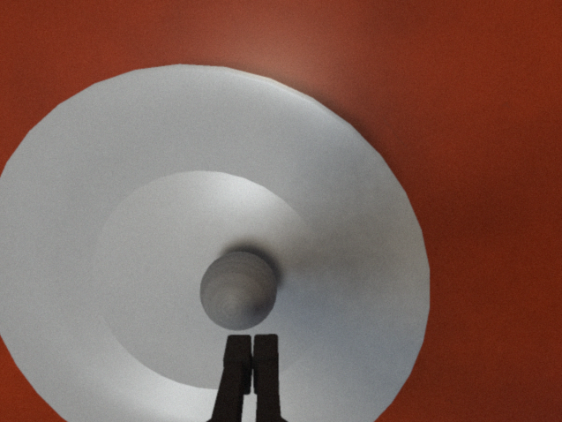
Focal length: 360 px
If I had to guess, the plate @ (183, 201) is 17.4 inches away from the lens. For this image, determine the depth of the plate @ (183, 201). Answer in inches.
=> Approx. 8.4 inches
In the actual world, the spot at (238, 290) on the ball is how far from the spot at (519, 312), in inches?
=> Approx. 6.9 inches
